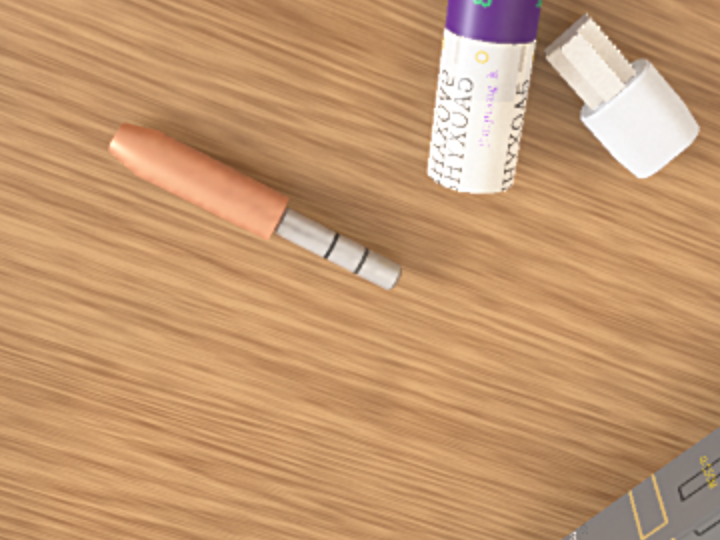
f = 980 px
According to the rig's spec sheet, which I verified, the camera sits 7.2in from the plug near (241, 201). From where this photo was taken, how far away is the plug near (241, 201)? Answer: No need to estimate: it's 7.2in.
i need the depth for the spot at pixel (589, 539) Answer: 8.5in from the camera.
